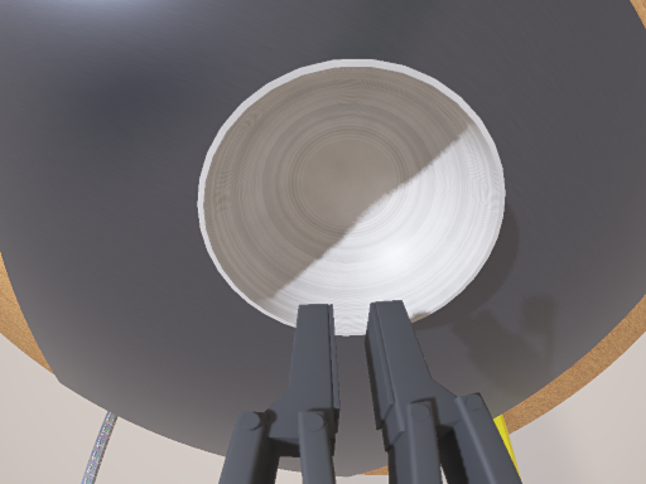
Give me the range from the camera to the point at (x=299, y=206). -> 7.5 in
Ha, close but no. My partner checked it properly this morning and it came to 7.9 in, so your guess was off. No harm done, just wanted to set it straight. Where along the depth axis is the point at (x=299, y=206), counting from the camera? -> 7.9 in
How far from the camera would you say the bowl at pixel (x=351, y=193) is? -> 7.7 in
